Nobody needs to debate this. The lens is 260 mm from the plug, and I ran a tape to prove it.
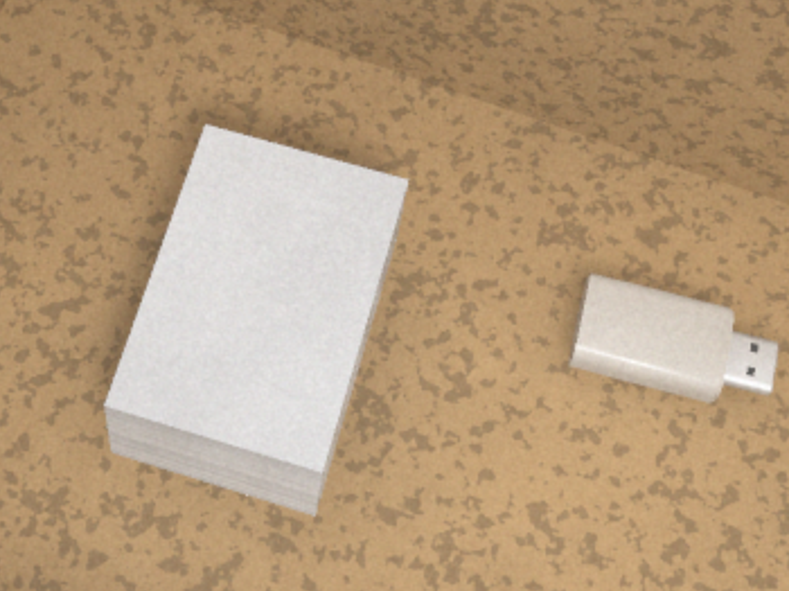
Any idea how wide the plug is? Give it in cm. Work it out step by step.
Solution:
Depth = 26.0 cm (given)
Endpoints: (665, 389), (687, 299)
Size in pixels = sqrt((687 - 665)^2 + (389 - 299)^2) = 93 px
Focal length ≈ 1810 px
Real size = depth * size in pixels / focal length = 26.0 * 93 / 1810 = 1.3 cm
